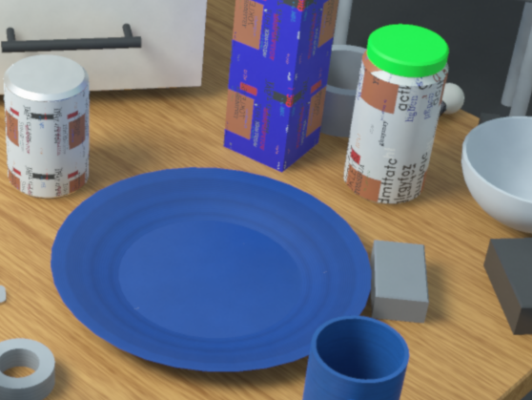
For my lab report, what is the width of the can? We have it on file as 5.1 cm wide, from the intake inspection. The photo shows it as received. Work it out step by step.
Real size: about 5.1 cm (your figure)
There's nothing to calculate: the width is 5.1 cm.
